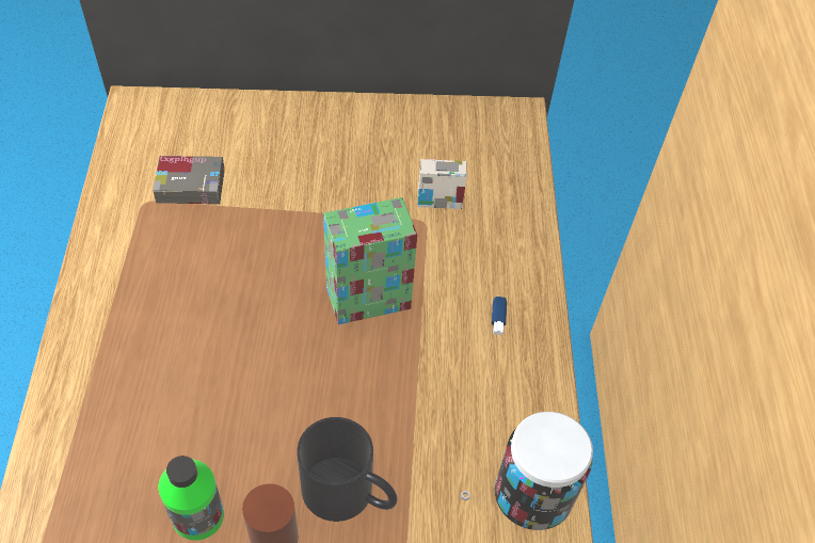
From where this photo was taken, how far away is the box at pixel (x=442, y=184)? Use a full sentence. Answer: The box at pixel (x=442, y=184) sits 123.9 cm from the camera.
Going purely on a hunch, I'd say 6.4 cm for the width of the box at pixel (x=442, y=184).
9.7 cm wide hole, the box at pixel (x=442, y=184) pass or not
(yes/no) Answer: Yes
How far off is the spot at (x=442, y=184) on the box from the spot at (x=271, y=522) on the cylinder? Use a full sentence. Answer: Measured point to point, the spot at (x=271, y=522) on the cylinder and the spot at (x=442, y=184) on the box are 54.7 cm apart.
